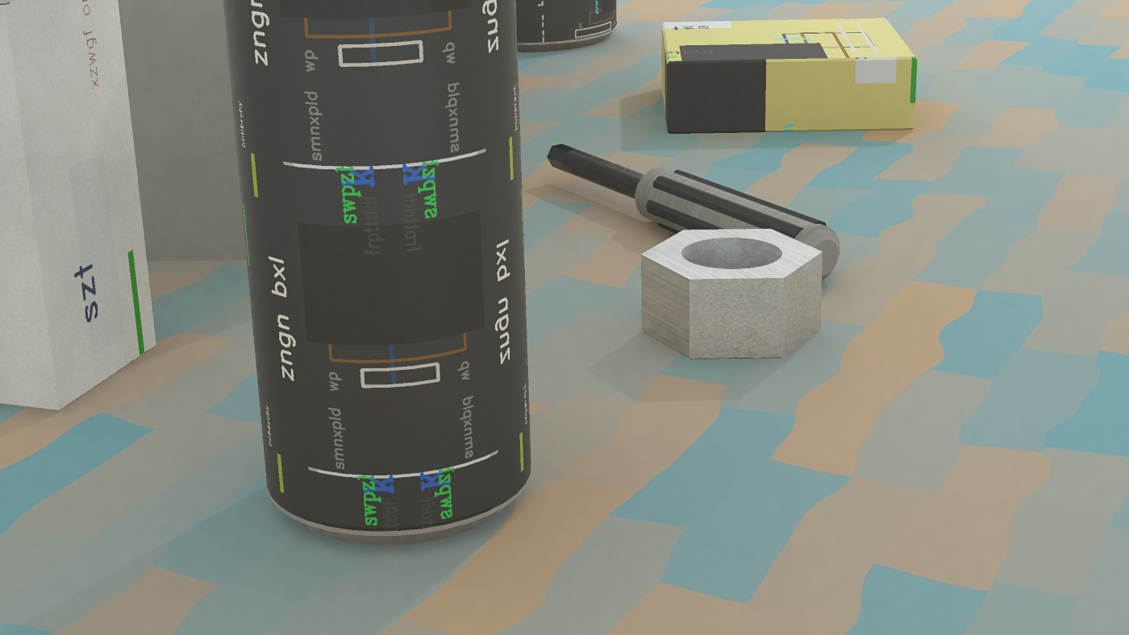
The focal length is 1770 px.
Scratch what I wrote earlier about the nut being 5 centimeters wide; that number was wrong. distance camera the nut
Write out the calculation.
Actual size ≈ 4.4 cm
Edges: (641, 294), (820, 294)
Size in the image = 820 - 641 = 179 px
Distance = focal length × actual size / size in the image = 1770 × 4.4 / 179 = 43.5 cm
